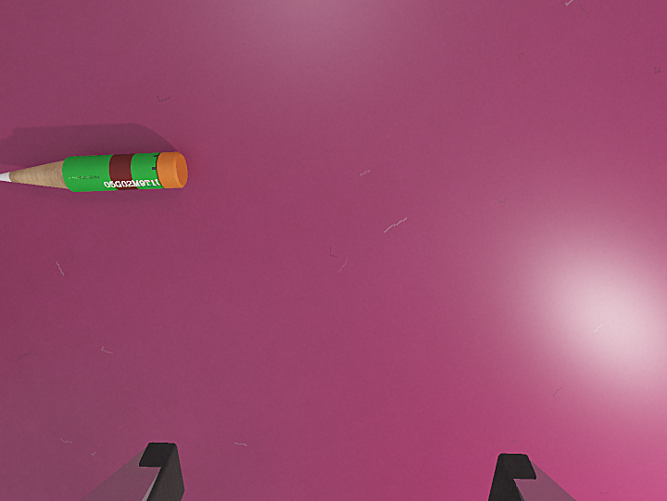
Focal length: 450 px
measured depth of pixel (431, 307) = 10 in
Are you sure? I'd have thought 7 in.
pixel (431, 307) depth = 10 in
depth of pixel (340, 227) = 10 in
